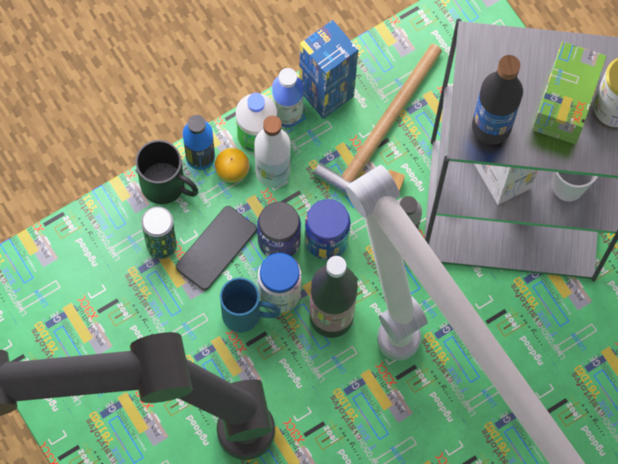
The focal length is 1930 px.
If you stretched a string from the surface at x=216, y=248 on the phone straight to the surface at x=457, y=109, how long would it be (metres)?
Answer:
0.64
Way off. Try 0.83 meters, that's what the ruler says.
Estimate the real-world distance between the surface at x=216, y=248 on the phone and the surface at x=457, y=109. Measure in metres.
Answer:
0.83
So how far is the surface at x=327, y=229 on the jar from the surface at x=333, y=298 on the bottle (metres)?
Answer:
0.23
